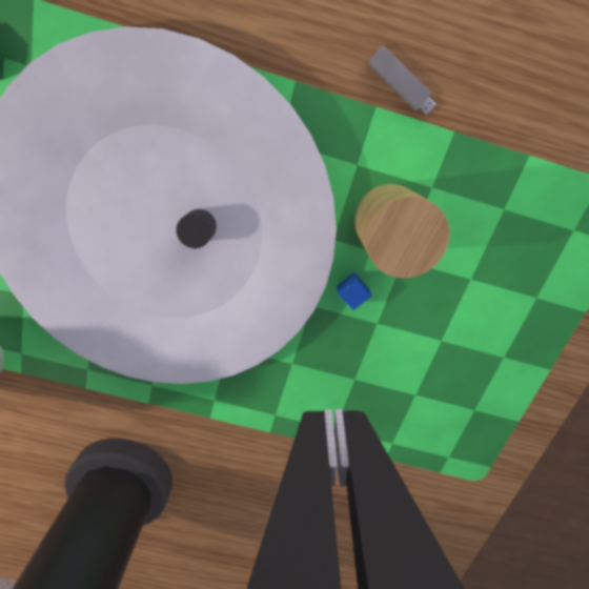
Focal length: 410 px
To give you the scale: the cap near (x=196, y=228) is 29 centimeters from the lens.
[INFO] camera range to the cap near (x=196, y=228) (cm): 29
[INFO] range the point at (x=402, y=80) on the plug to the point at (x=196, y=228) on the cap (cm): 17.2
